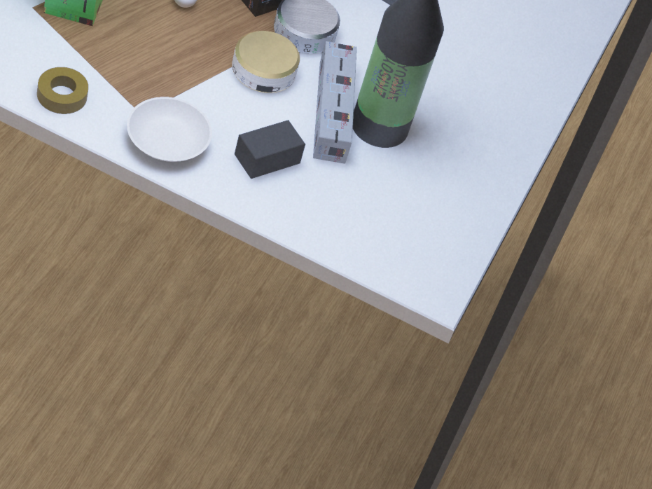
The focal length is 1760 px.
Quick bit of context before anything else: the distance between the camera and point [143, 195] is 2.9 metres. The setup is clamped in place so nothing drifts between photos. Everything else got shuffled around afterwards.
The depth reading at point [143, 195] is 2.9 metres.
